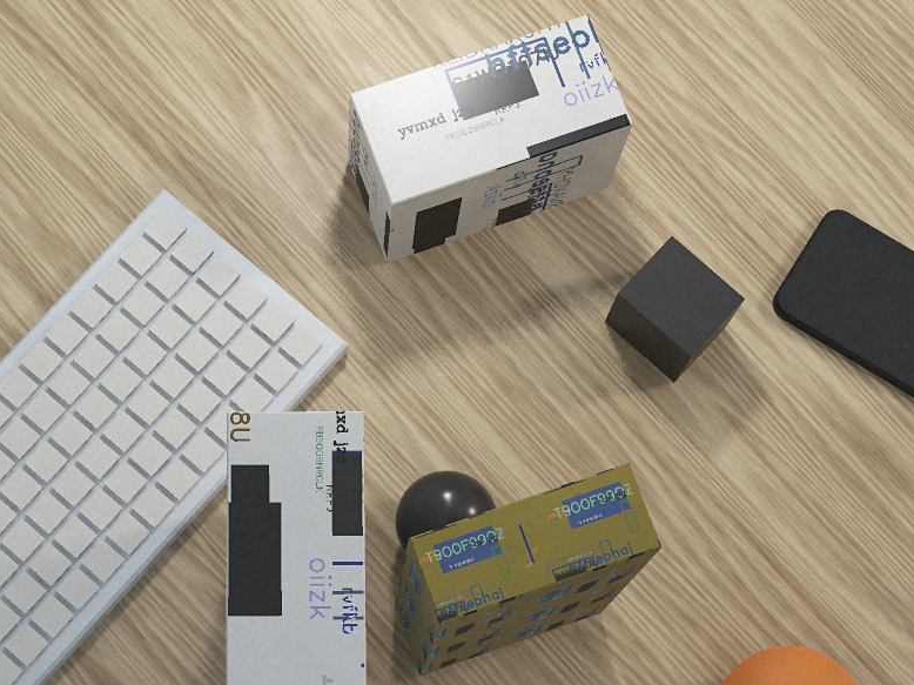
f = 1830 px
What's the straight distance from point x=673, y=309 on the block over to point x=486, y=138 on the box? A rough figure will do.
13 cm.
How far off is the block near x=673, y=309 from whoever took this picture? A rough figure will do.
92 cm.
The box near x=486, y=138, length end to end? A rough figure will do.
14 cm.
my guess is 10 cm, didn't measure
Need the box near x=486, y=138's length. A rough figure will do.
14 cm.
